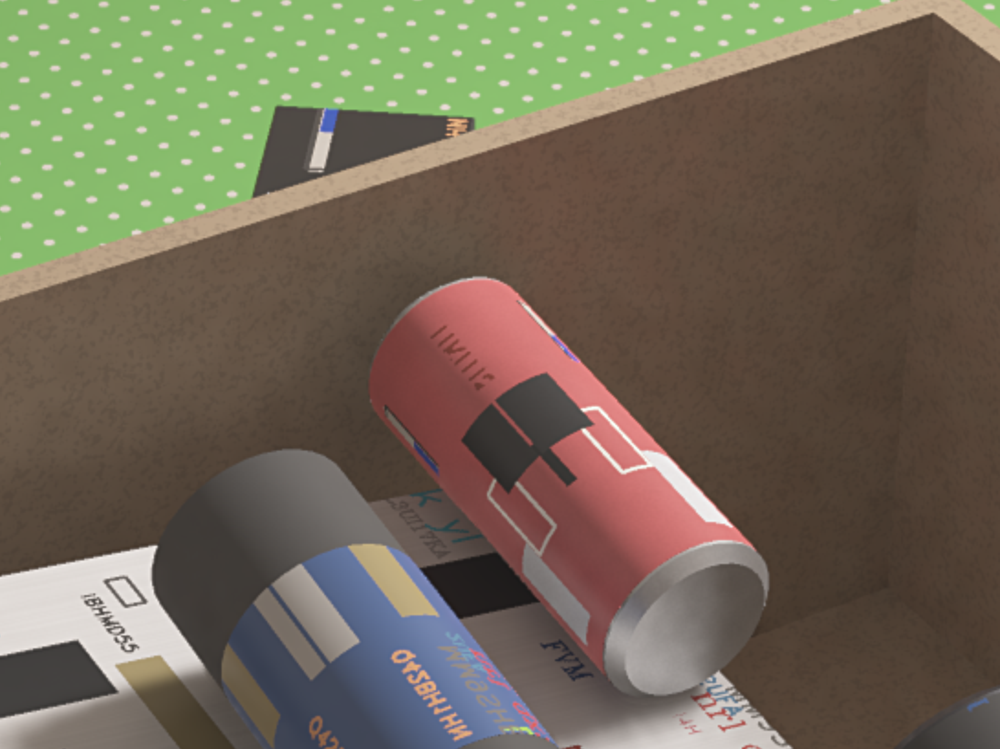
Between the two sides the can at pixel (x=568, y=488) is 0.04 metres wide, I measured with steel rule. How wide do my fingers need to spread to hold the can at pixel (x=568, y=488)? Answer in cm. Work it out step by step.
Physical span: about 4.0 cm (given)
So the width is 4.0 cm.
